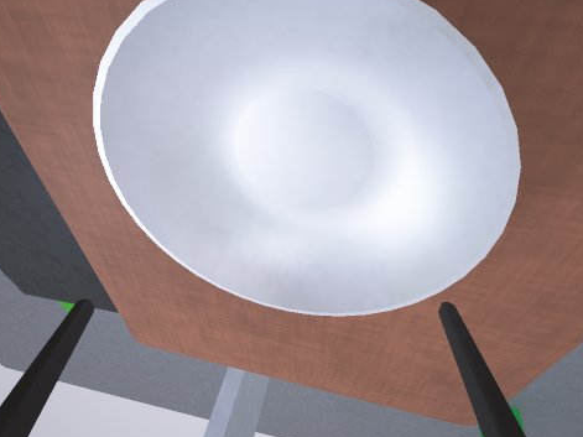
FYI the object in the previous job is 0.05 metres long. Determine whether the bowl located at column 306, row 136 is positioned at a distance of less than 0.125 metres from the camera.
nope
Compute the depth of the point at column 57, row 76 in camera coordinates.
0.175 metres
